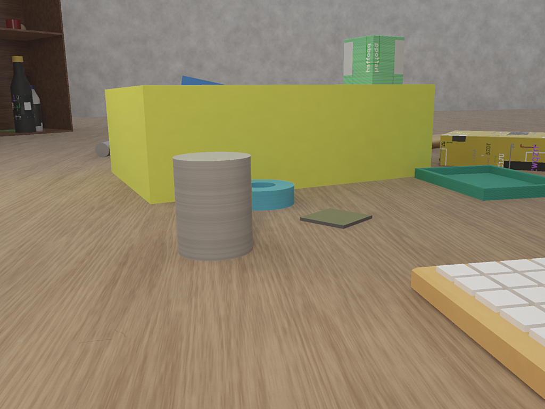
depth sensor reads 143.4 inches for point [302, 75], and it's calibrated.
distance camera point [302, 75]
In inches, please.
143.4 inches, going by the figure you gave.

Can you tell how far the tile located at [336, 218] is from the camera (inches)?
That's 20.7 inches.

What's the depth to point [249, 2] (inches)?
The depth is 137.7 inches.

